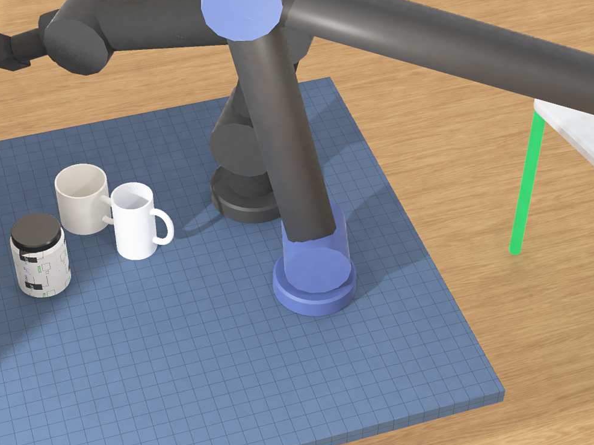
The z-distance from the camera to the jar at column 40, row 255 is 1.91 metres.
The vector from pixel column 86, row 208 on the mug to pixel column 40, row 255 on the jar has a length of 0.16 metres.
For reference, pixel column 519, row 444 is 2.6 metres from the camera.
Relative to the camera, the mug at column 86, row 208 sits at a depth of 2.05 metres.
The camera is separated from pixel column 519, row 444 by 2.6 metres.
